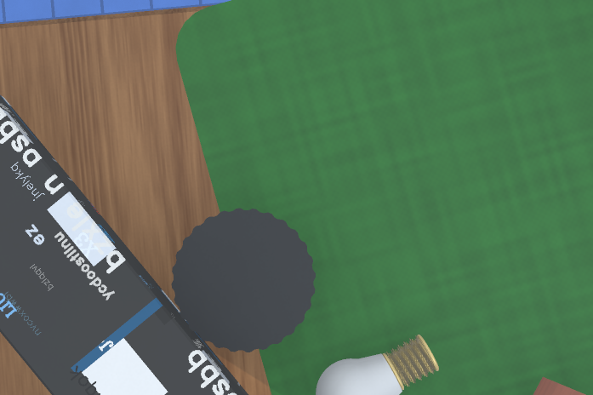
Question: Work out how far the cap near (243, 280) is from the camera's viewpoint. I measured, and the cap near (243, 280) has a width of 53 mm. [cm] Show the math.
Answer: Physical size ≈ 5.3 cm (your figure)
Edge pixels: (173, 280), (313, 280)
Apparent size = 313 - 173 = 140 px
Focal length ≈ 1210 px
Depth = focal length × physical size / apparent size = 1210 × 5.3 / 140 = 45.8 cm
